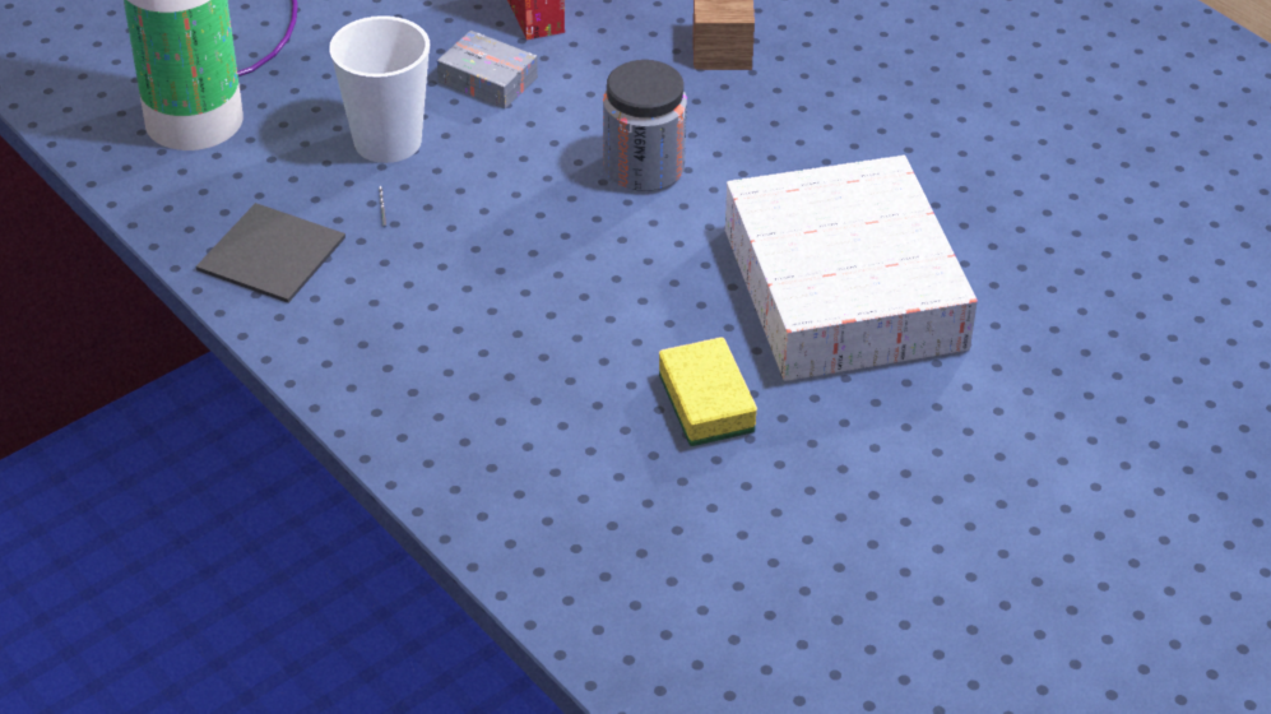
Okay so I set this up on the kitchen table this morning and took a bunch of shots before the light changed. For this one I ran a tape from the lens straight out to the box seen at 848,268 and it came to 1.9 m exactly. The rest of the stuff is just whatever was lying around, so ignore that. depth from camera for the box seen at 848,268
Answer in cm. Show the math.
Depth ≈ 190.0 cm (from the question)
So the depth is 190.0 cm.
